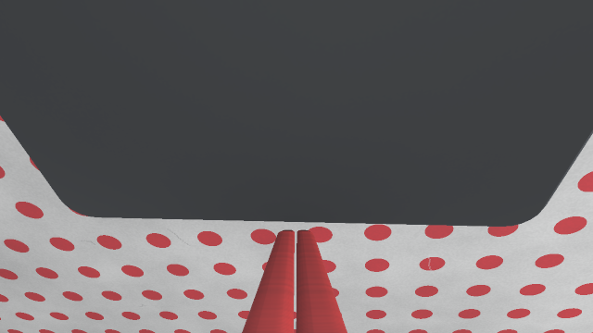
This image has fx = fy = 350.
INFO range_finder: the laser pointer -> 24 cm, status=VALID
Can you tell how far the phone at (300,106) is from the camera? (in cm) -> 8 cm
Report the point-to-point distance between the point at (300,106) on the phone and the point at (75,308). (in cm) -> 16.9 cm
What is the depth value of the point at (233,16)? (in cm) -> 6.7 cm
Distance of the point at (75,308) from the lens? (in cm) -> 17.5 cm
